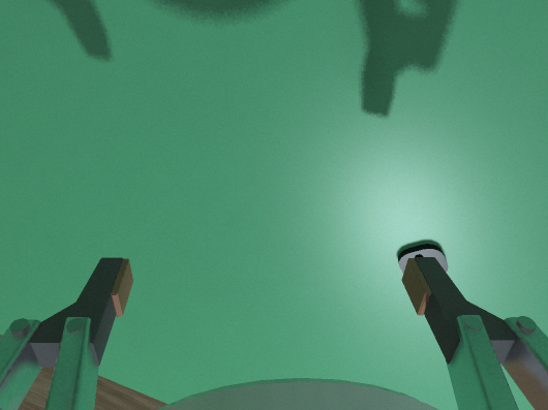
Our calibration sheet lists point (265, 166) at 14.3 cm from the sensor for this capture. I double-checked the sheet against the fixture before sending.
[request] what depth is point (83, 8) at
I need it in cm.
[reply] 11.3
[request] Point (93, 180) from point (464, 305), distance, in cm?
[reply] 13.4
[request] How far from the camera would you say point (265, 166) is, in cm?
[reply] 14.3
